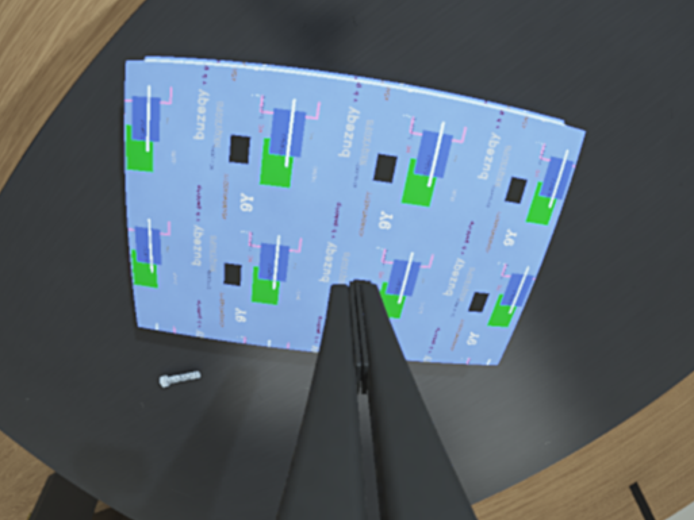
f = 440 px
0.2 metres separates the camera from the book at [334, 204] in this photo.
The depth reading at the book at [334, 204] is 0.2 metres.
